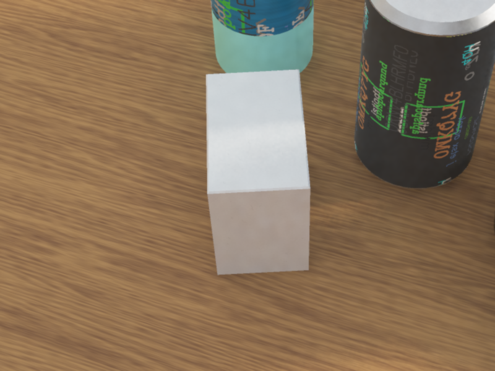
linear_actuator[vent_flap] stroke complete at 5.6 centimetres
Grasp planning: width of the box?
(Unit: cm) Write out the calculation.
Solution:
Depth ≈ 43.7 cm
Endpoints: (207, 174), (308, 169)
Apparent size = sqrt((308 - 207)^2 + (174 - 169)^2) = 101 px
Focal length ≈ 950 px
True size = depth * apparent size / focal length = 43.7 * 101 / 950 = 4.6 cm
